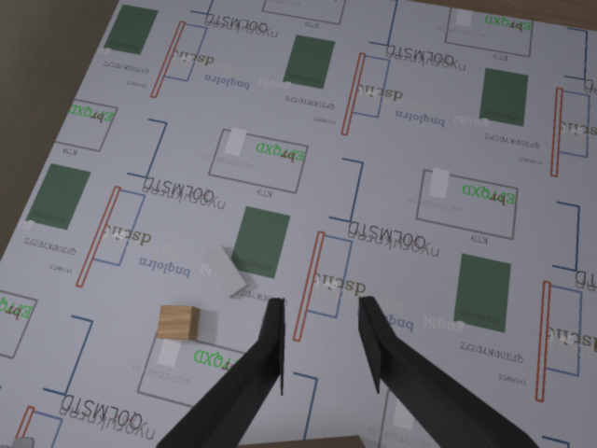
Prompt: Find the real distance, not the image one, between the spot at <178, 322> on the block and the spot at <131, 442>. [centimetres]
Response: 14.2 centimetres

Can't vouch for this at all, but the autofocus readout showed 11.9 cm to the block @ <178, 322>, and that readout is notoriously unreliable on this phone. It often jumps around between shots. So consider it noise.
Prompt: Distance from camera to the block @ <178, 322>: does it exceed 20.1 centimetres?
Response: yes

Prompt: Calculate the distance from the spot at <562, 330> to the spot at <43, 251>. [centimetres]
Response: 63.5 centimetres

